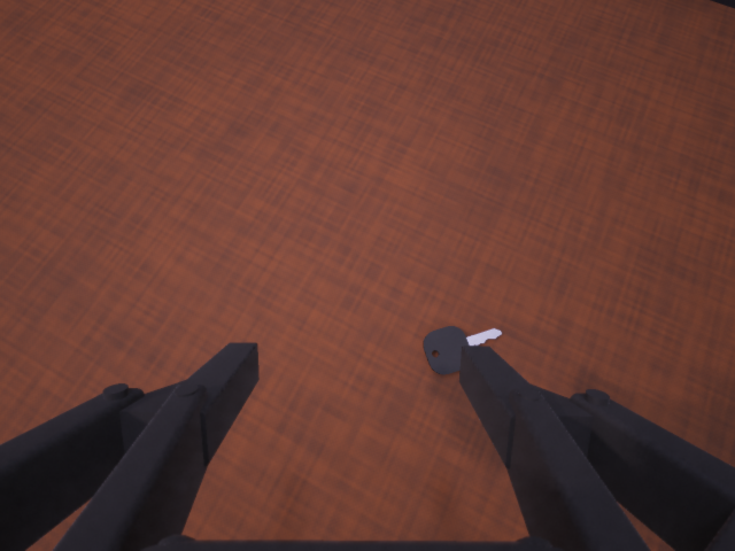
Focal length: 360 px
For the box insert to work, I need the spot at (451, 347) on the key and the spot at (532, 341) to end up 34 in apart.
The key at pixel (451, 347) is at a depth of 8 in.
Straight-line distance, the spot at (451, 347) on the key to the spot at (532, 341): 2 in.
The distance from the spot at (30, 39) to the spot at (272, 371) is 12 in.
